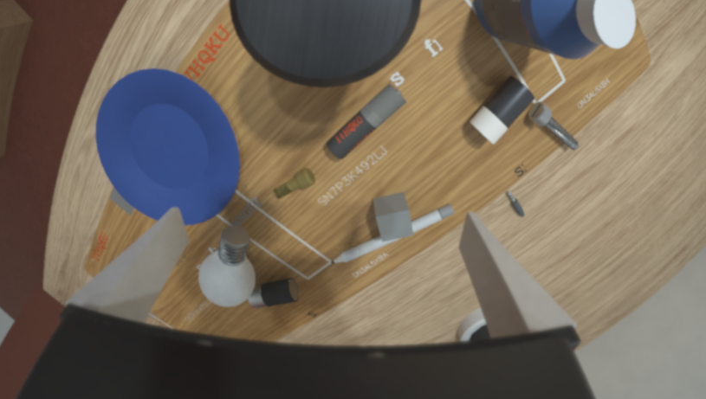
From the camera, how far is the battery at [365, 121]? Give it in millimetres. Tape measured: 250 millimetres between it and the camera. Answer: You said it's 250 millimetres.
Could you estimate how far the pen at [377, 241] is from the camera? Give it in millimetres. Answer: 333 millimetres.
